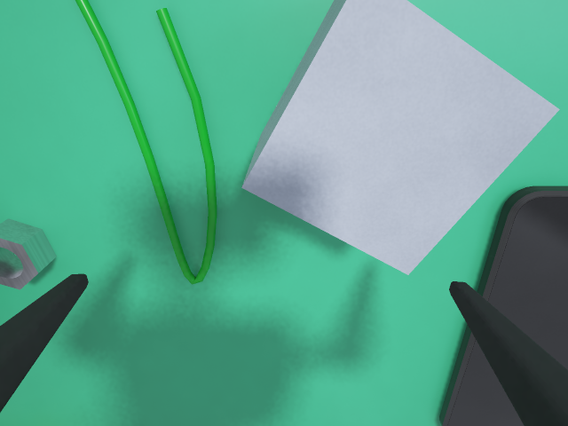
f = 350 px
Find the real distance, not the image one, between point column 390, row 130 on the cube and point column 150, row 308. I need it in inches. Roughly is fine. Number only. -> 6
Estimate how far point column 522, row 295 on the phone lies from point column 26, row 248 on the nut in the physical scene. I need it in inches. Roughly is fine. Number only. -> 9
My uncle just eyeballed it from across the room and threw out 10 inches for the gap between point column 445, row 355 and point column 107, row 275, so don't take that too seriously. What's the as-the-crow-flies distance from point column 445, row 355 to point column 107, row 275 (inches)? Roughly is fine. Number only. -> 7
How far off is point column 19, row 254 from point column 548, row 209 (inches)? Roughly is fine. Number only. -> 9
